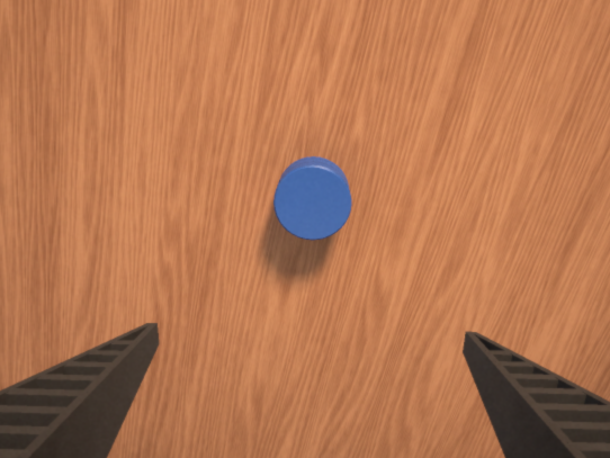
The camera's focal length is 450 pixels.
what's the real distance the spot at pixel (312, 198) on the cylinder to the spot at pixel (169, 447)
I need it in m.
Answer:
0.199 m
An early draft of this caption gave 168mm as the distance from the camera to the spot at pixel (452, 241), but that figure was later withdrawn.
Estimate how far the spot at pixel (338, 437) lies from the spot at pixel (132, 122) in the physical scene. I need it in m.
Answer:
0.222 m
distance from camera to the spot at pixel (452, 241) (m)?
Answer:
0.24 m
